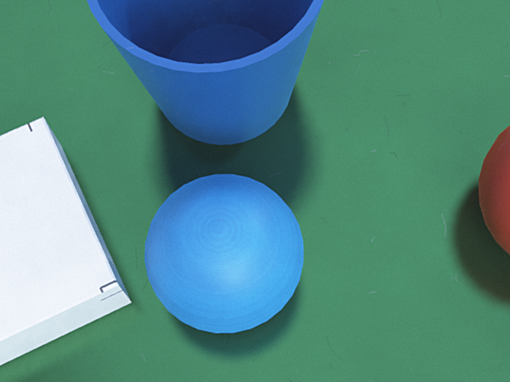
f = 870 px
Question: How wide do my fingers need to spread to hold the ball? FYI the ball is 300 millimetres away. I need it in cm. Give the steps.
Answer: Depth ≈ 30.0 cm (given)
Edge pixels: (153, 288), (295, 217)
Apparent size = sqrt((295 - 153)^2 + (288 - 217)^2) = 159 px
Actual size = depth * apparent size / focal length = 30.0 * 159 / 870 = 5.5 cm
